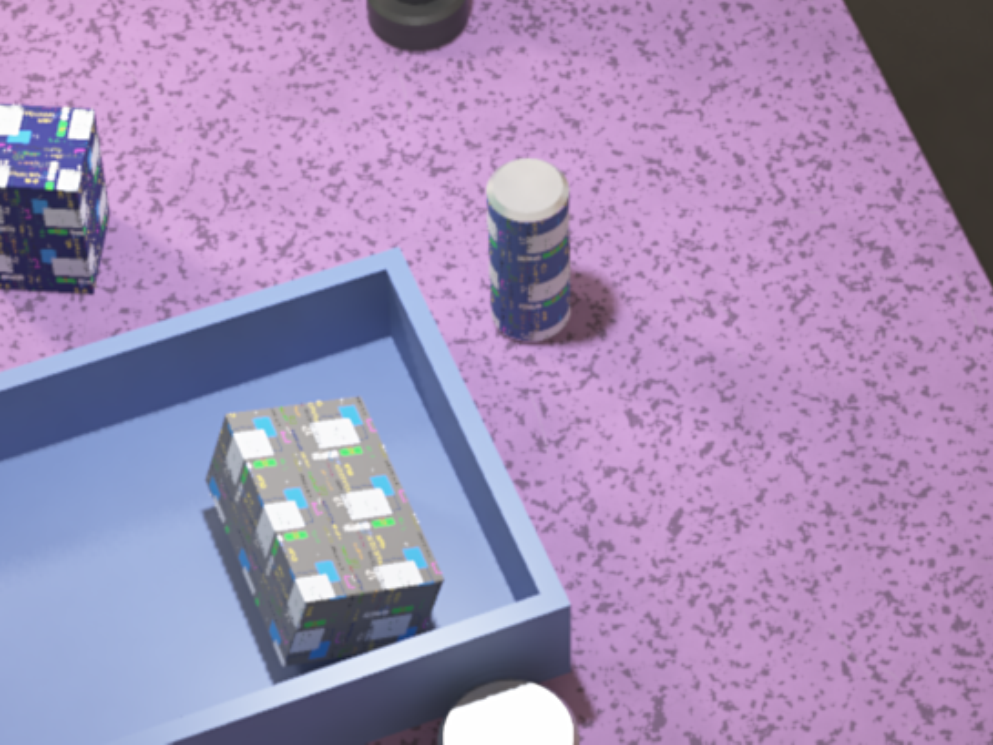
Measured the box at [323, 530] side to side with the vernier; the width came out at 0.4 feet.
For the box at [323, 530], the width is 0.4 feet.
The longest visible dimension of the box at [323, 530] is 0.6 feet.
